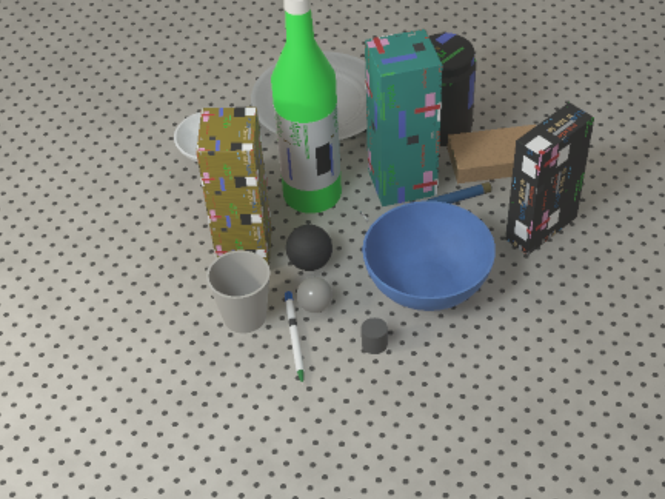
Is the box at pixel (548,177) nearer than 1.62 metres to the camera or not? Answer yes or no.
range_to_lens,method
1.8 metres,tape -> No.
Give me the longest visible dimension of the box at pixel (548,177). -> ~0.23 metres.
